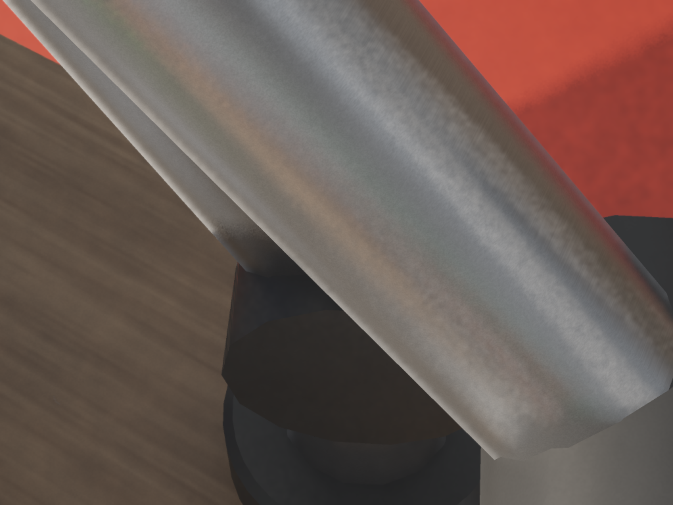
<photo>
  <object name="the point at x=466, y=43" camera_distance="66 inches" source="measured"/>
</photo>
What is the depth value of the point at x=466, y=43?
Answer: 66 inches
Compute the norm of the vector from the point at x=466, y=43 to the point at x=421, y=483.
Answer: about 47.2 inches
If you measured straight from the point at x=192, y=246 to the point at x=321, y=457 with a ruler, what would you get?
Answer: about 5.8 inches
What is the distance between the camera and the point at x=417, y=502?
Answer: about 20.8 inches
